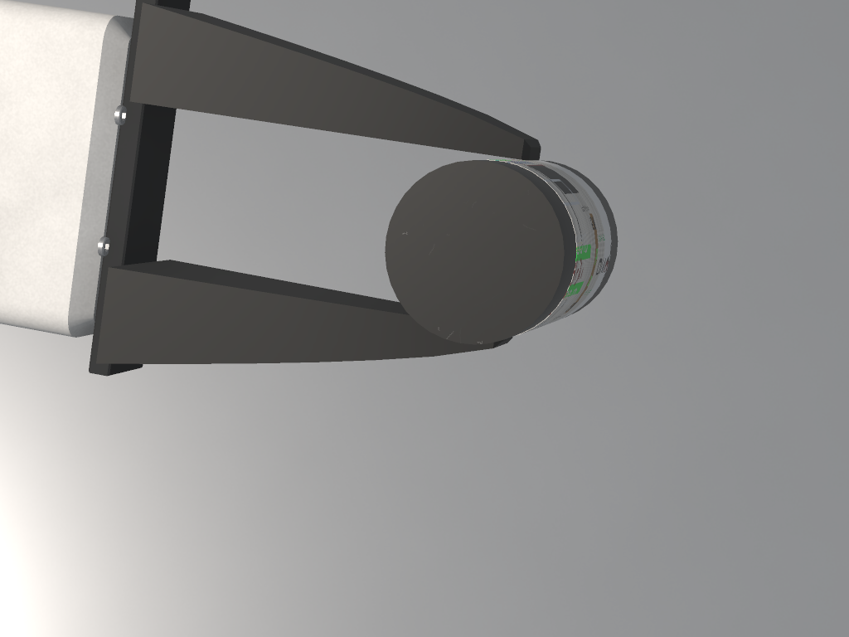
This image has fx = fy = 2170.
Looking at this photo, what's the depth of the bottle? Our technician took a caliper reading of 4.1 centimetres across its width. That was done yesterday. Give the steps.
Actual size = 4.1 cm, as given
Opposite edges: (501, 160), (501, 339)
Apparent size = 339 − 160 = 179 px
Depth = focal length × actual size ÷ apparent size = 2170 × 4.1 ÷ 179 = 49.7 cm
